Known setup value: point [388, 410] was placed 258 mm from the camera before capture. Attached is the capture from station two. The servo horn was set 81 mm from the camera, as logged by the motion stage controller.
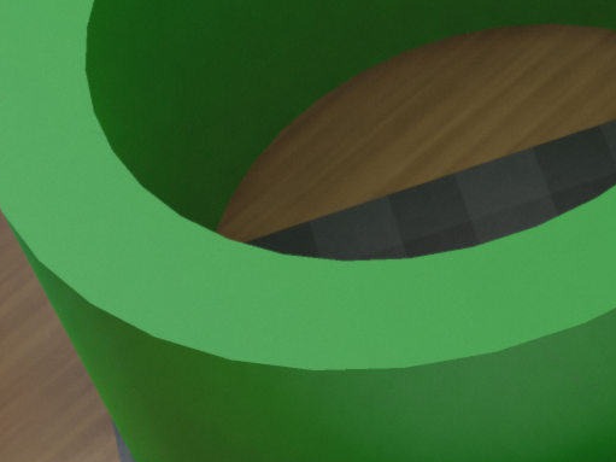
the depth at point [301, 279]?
262 mm
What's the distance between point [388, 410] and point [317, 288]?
14 mm
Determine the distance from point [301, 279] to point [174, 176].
62 mm
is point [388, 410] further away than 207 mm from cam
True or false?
True
